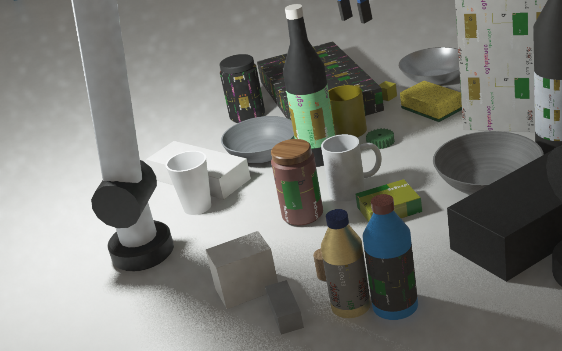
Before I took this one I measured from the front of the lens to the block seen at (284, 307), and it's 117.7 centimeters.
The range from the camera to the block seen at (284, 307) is 117.7 centimeters.
